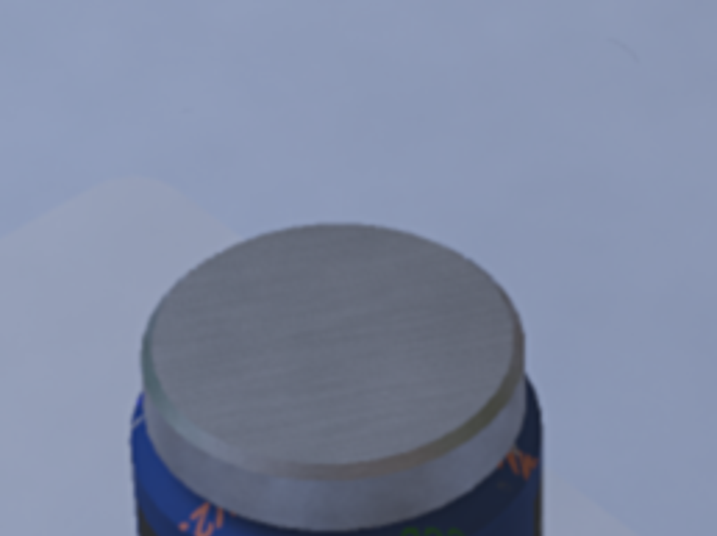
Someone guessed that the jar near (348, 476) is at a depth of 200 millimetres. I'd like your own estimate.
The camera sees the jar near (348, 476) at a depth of 829 millimetres.
